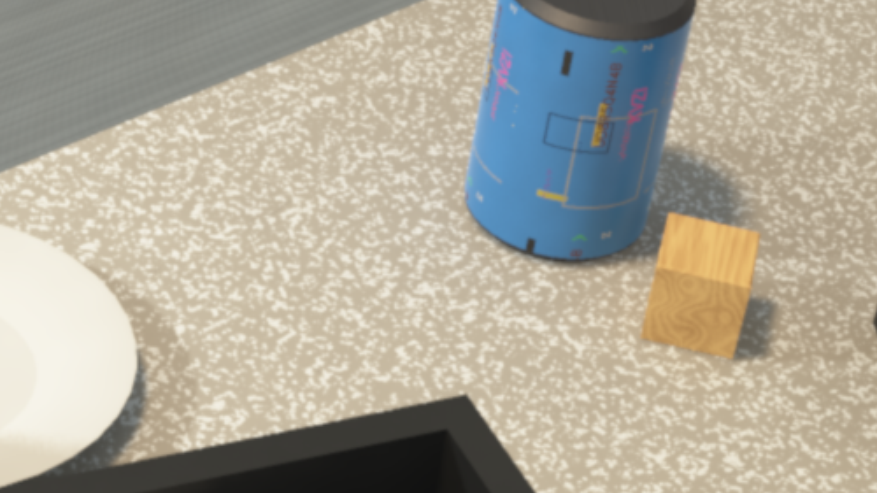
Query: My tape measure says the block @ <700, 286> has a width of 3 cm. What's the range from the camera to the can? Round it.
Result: 87 cm
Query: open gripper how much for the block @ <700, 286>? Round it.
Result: 3 cm
